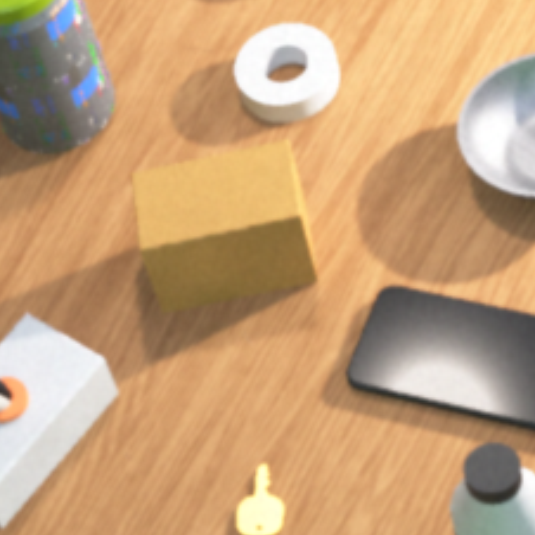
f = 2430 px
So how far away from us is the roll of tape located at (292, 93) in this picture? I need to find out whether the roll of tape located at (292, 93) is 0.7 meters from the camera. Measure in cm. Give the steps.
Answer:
True span ≈ 6.2 cm
Edges: (241, 84), (335, 61)
Span in pixels = √((335 − 241)² + (84 − 61)²) = 97 px
Distance from the camera = focal length × true span / span in pixels = 2430 × 6.2 / 97 = 155.3 cm
